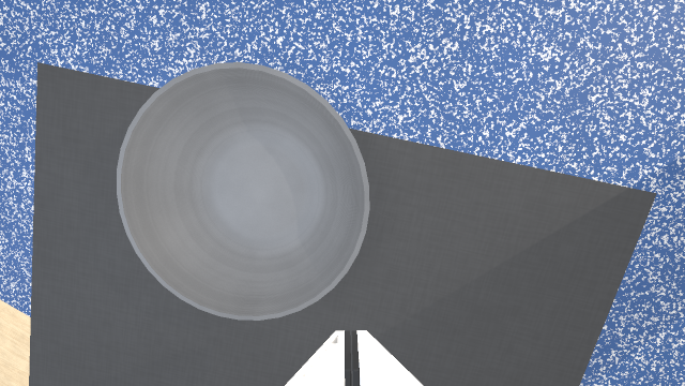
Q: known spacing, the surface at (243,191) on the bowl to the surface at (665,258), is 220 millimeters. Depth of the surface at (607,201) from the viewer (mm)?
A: The camera is 146 millimeters from the surface at (607,201).
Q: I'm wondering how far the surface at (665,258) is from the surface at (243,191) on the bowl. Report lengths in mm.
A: 220 millimeters
